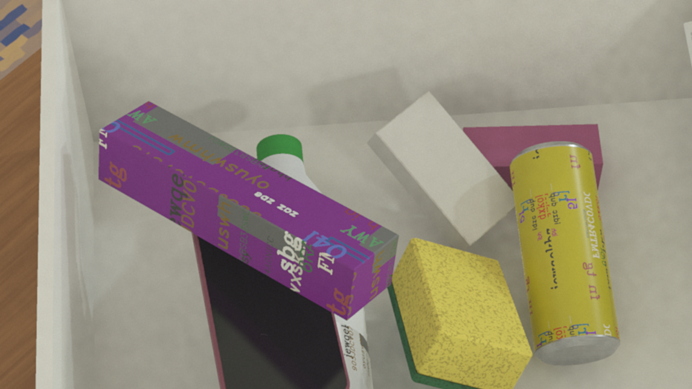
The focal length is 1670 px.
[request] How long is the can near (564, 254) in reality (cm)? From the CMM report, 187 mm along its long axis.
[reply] 18.7
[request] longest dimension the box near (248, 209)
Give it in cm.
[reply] 25.7
